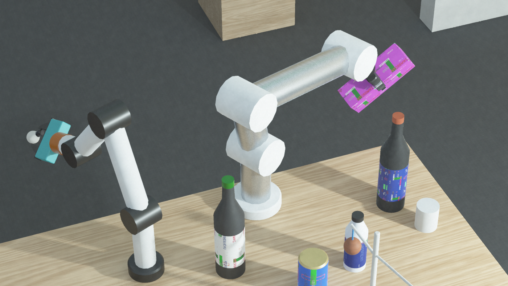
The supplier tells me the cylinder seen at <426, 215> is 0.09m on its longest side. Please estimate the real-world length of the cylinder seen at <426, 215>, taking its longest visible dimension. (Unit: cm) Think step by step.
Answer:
Actual span = 9.0 cm (from the question)
So the length is 9.0 cm.
